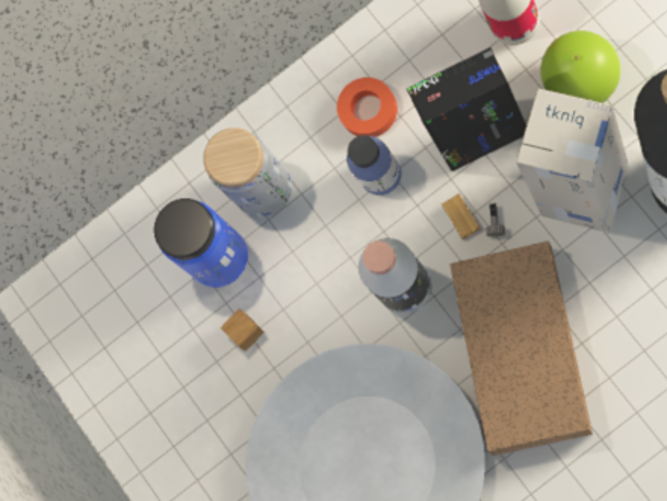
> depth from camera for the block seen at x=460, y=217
205 centimeters
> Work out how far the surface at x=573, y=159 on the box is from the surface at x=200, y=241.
38 centimeters
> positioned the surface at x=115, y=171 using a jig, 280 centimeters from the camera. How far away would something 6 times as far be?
1680 centimeters
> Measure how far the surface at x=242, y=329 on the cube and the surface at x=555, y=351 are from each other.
32 centimeters
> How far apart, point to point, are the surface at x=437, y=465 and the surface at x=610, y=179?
33 centimeters
